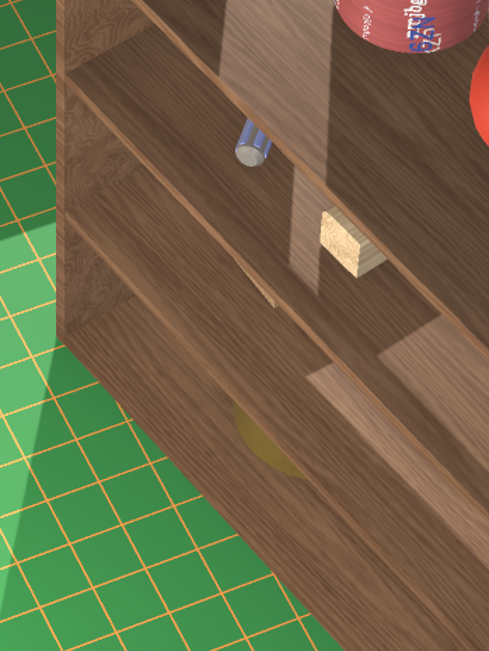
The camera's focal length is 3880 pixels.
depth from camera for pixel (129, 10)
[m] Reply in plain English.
That's 2.32 metres.
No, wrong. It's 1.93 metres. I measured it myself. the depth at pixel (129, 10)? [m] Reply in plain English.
That's 1.93 metres.
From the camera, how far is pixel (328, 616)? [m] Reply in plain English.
2.01 metres.
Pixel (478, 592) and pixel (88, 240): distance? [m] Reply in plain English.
Straight line: 0.29 metres.
